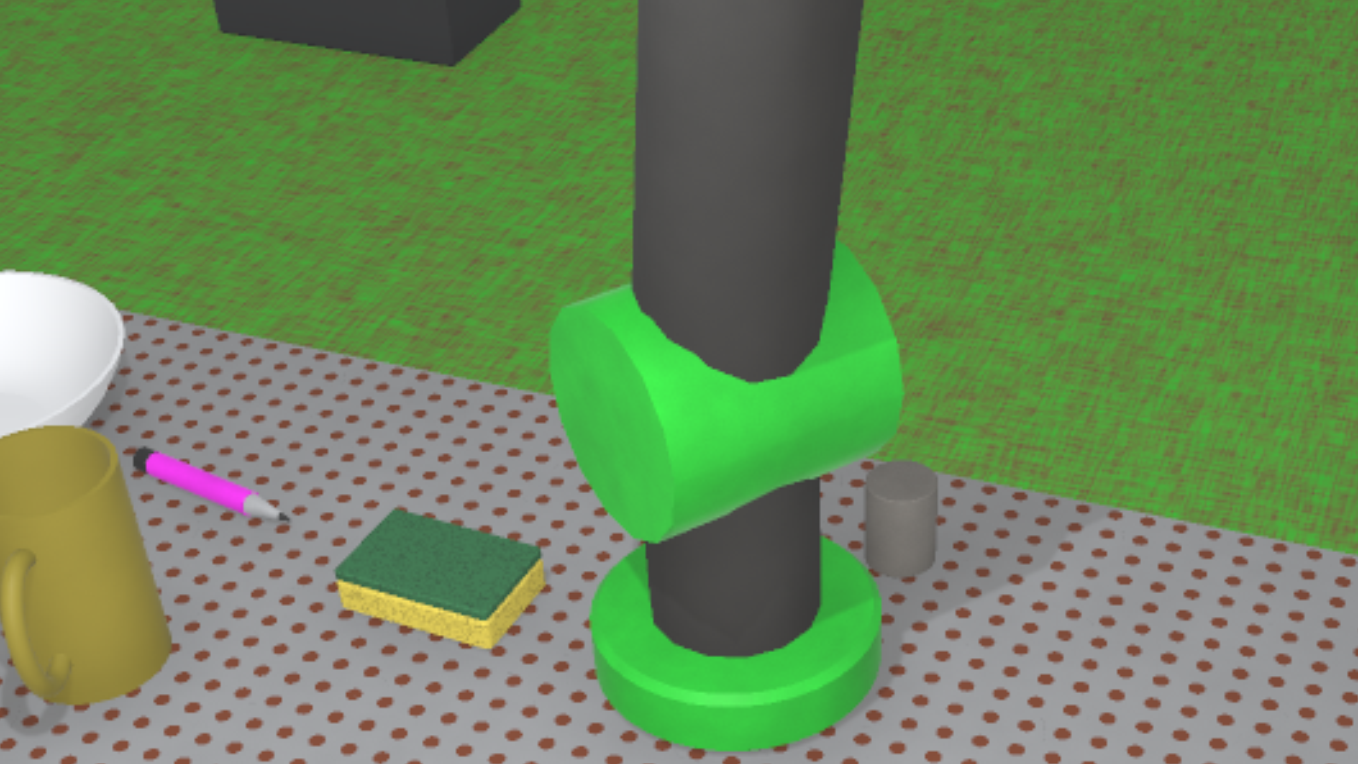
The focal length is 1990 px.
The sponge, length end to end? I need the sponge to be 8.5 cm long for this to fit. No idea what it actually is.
Roughly 9.3 cm.
